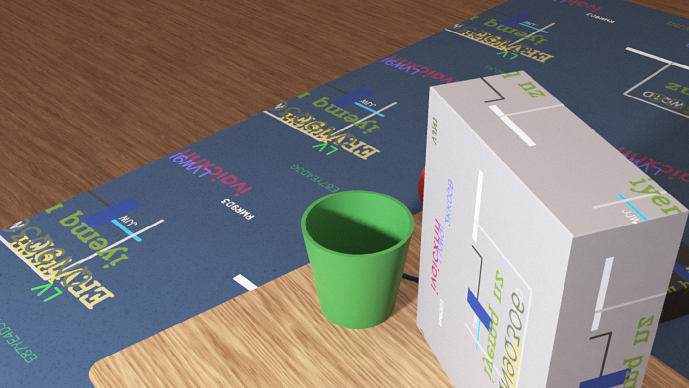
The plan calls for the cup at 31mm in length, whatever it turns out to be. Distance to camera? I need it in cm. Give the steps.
Actual size: about 9.9 cm
Edge pixels: (333, 322), (365, 190)
Size in the image = sqrt((365 - 333)^2 + (322 - 190)^2) = 136 px
Focal length: about 850 px
Distance from the camera = focal length * actual size / size in the image = 850 * 9.9 / 136 = 61.9 cm
